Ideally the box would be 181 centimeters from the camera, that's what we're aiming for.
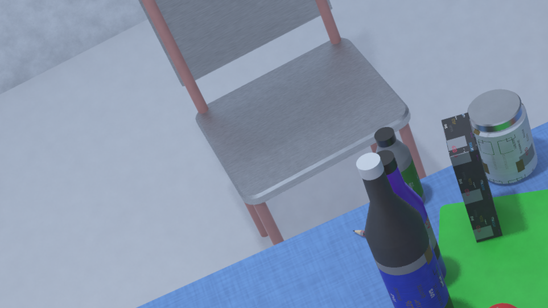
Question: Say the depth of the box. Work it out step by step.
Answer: True size ≈ 18.9 cm
Edges: (453, 117), (489, 239)
Apparent size = √((489 - 453)² + (239 - 117)²) = 127 px
Focal length ≈ 1150 px
Distance = focal length · true size / apparent size = 1150 · 18.9 / 127 = 171.1 cm
